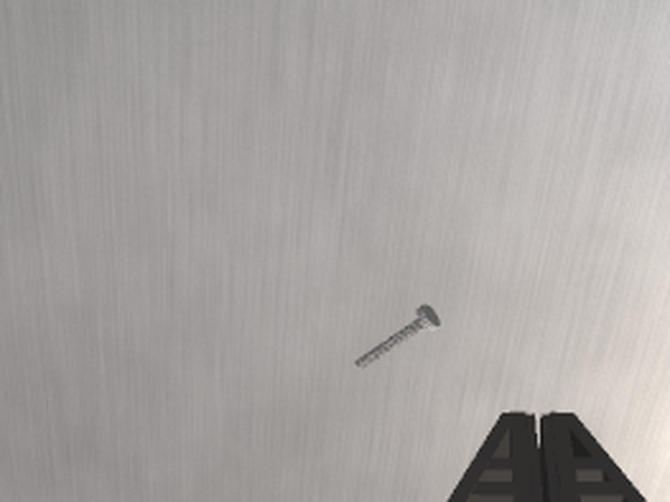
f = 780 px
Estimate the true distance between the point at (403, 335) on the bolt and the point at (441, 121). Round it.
2 inches
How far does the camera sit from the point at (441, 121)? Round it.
7 inches
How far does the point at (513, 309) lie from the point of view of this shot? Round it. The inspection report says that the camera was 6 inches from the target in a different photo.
8 inches
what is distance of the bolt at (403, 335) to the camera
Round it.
8 inches
